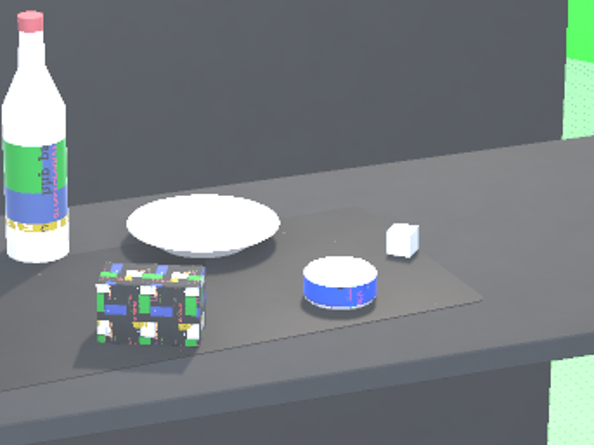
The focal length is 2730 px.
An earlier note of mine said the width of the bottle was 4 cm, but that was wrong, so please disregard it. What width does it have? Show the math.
Distance ≈ 325.7 cm
Endpoints: (4, 138), (64, 136)
Apparent size = sqrt((64 - 4)^2 + (138 - 136)^2) = 60 px
Actual size = distance * apparent size / focal length = 325.7 * 60 / 2730 = 7.2 cm
